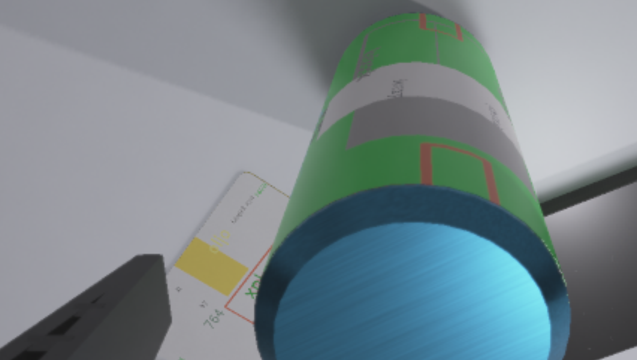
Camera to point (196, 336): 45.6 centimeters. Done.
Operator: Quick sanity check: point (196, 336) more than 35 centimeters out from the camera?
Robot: Yes
